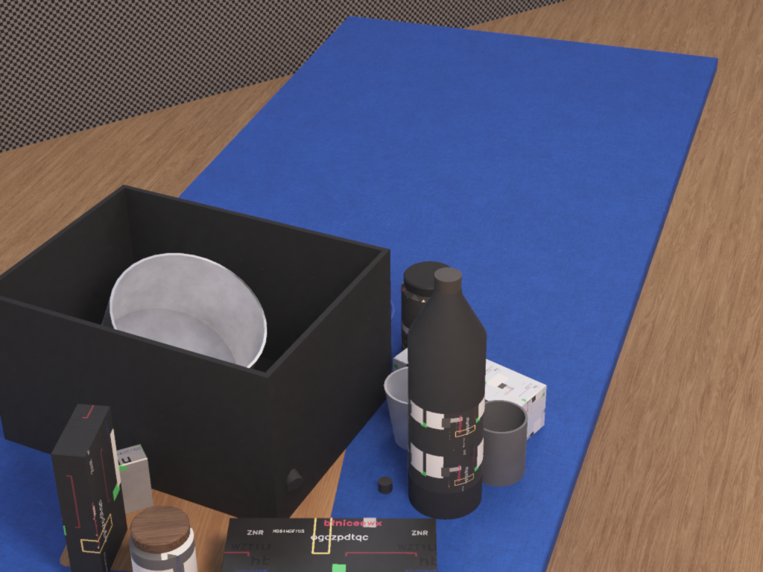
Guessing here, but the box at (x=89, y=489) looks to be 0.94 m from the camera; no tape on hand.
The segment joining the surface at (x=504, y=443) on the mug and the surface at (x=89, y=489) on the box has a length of 0.49 m.
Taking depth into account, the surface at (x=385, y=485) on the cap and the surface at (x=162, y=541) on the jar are 0.32 m apart.
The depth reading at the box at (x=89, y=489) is 1.52 m.
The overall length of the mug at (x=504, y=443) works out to 0.1 m.
